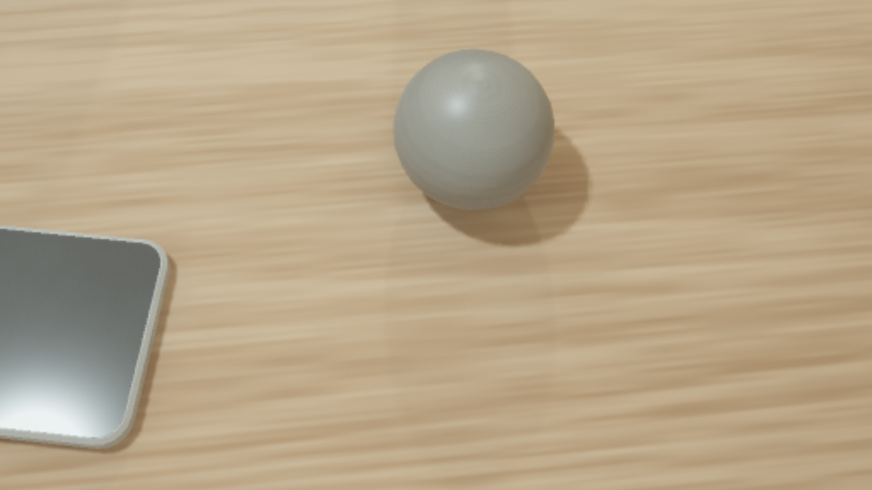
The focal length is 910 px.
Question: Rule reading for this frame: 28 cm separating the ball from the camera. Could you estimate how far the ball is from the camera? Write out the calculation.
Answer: Depth ≈ 28.0 cm (from the question)
There's nothing to calculate: the depth is 28.0 cm.
